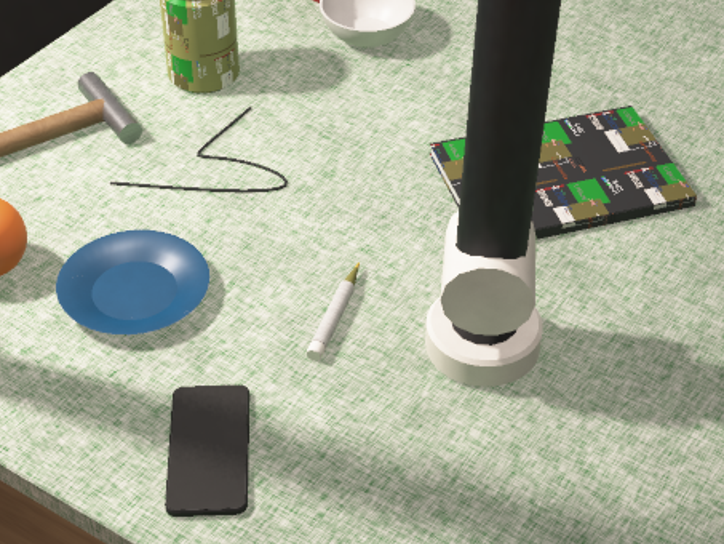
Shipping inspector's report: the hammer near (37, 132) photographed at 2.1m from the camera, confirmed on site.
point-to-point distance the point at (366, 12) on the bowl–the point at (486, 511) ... 1m
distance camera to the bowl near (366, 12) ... 2.4m
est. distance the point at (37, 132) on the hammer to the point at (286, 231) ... 0.4m
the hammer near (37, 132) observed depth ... 2.1m
